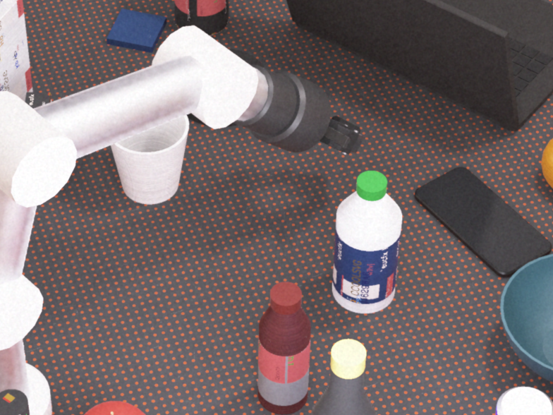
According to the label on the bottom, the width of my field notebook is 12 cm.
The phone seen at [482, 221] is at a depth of 195 cm.
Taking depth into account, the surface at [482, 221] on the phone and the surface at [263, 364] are 35 cm apart.
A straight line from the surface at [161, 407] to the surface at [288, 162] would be 37 cm long.
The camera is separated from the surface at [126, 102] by 162 cm.
